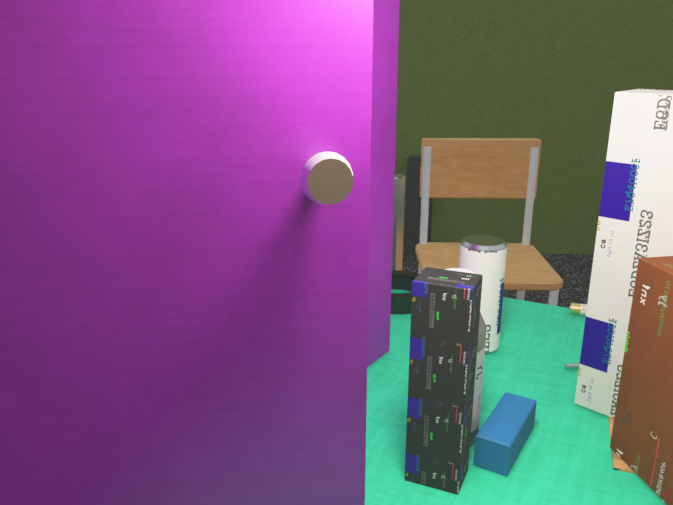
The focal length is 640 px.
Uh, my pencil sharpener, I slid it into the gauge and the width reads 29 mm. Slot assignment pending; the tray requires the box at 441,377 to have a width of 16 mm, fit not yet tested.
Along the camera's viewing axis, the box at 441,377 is 495 mm out.
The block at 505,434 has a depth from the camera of 547 mm.
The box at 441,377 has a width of 51 mm.
